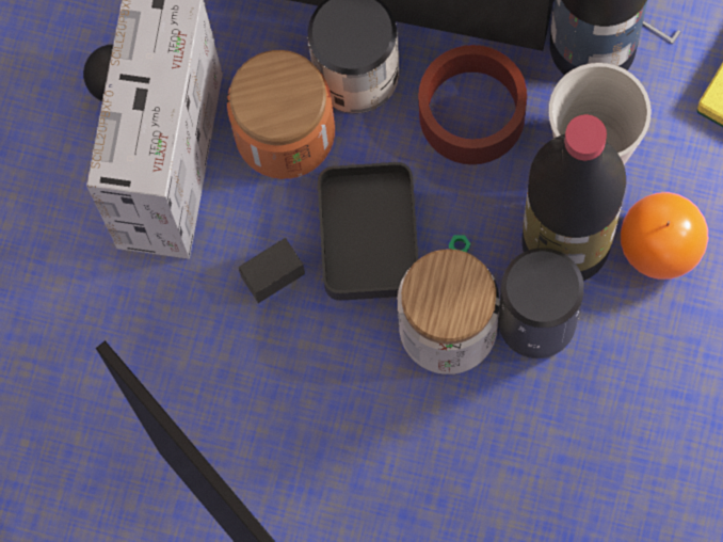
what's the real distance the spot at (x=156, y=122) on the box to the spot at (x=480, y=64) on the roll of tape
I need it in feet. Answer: 1.1ft
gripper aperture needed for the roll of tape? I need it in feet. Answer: 0.3ft
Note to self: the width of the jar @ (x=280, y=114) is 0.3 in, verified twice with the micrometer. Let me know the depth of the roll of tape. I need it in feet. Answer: 7ft
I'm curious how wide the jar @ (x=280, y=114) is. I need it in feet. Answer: That 0.3 in doesn't fit this picture. I'd estimate 0.3ft.
